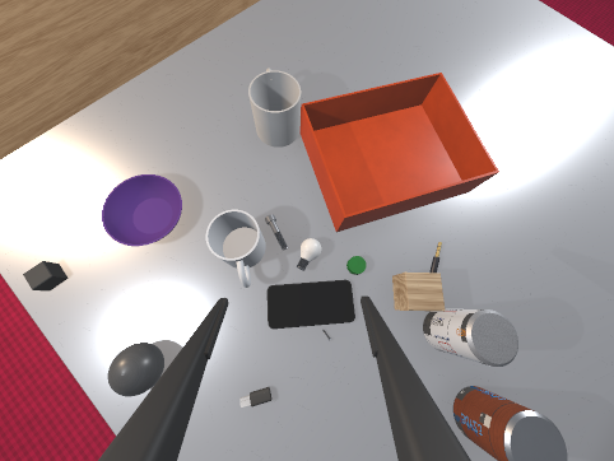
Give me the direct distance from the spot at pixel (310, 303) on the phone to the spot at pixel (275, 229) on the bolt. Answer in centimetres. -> ~13.8 cm
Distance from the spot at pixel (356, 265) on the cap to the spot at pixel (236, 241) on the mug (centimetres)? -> ~21.2 cm
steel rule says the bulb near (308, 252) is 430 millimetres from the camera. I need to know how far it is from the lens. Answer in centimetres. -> 43 cm
